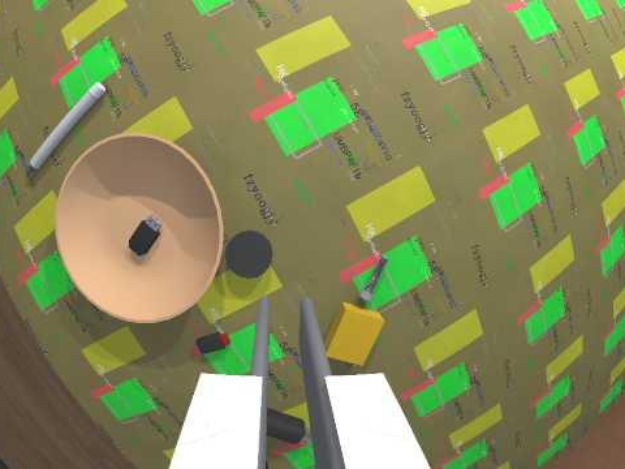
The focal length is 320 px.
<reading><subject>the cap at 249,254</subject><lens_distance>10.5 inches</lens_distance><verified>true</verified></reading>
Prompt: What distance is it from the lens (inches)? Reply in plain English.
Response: 10.5 inches, as you mentioned.

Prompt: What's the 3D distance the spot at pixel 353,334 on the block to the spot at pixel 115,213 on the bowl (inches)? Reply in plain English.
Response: I get 9.7 inches.

